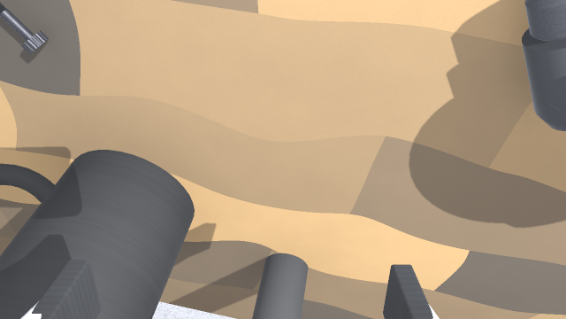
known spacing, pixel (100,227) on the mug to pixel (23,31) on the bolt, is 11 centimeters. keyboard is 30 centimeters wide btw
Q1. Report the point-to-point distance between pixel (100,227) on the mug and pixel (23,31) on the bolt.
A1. 11 centimeters

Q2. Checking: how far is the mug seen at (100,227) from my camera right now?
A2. 22.8 centimeters

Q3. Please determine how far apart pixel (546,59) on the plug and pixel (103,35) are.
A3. 20.1 centimeters

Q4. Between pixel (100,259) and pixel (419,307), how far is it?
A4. 17 centimeters

